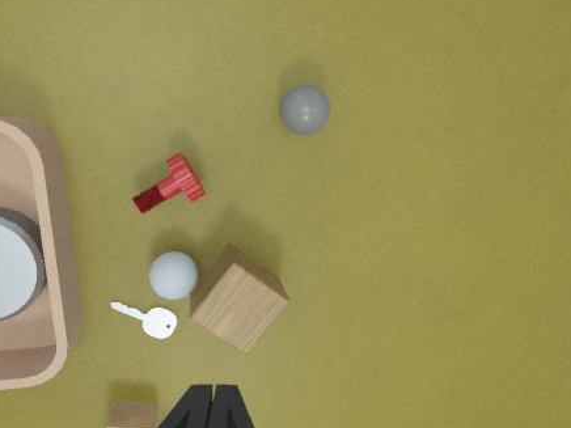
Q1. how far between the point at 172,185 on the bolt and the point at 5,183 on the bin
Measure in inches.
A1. 5.1

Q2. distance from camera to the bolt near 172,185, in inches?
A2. 14.7

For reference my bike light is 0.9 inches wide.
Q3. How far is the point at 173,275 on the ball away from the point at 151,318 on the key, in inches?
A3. 2.6

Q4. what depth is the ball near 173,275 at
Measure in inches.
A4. 14.9

